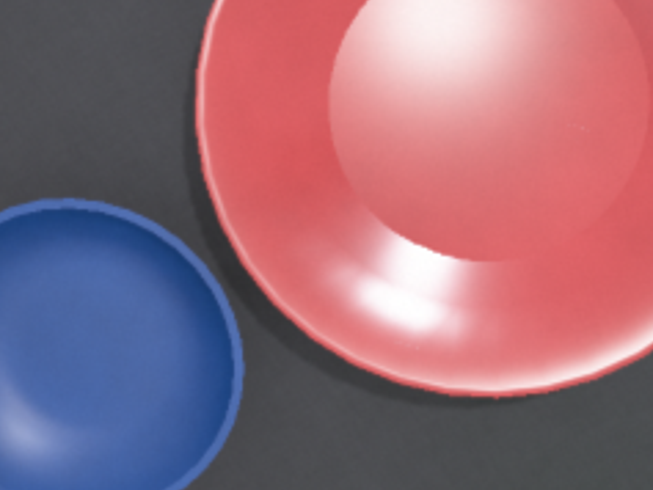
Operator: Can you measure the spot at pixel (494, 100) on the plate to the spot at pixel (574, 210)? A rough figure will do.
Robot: 2 inches
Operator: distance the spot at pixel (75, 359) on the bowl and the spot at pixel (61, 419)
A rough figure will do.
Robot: 1 inch
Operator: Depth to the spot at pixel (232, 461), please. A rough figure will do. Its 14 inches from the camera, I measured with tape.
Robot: 14 inches
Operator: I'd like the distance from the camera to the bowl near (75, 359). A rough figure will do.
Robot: 14 inches
